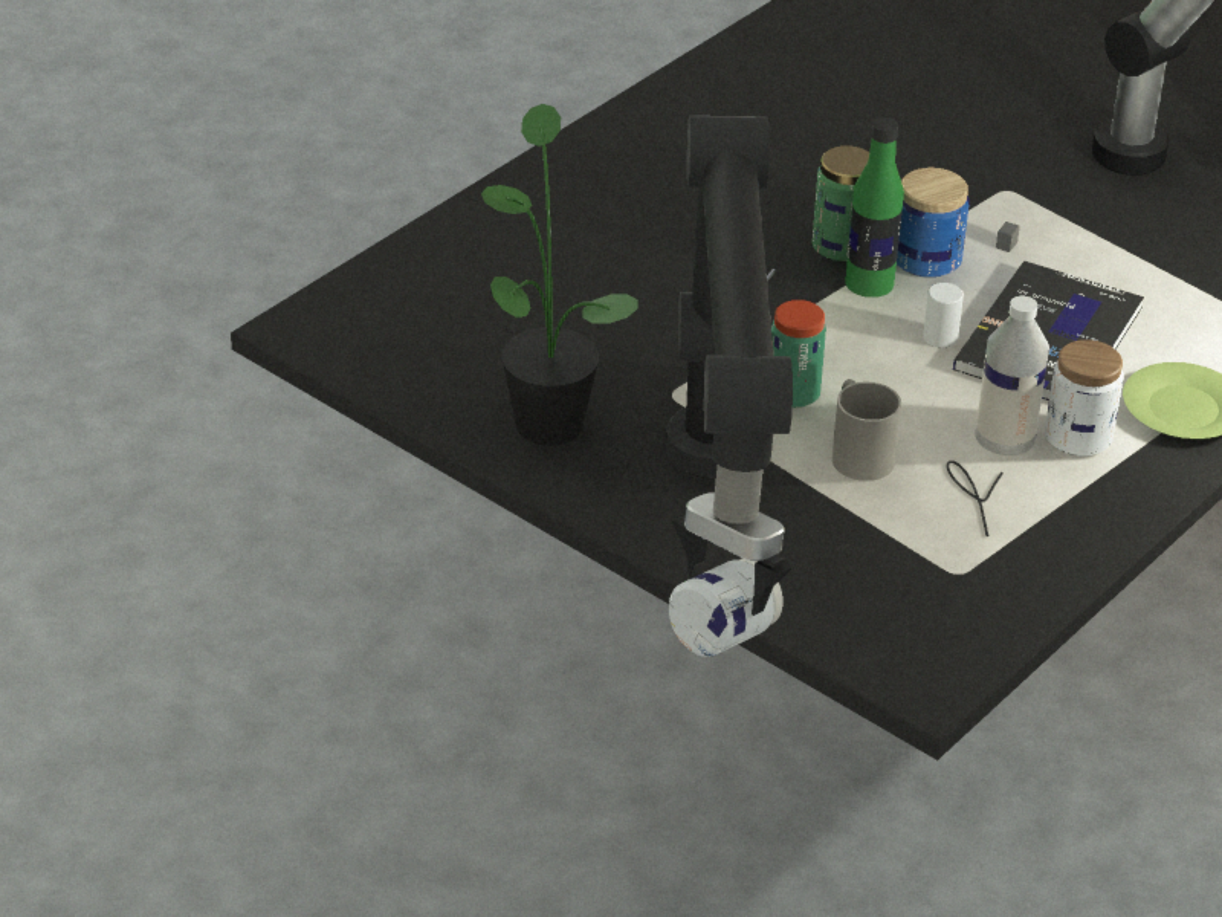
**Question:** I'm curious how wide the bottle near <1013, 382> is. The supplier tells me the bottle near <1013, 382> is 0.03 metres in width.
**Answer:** 0.03 metres.

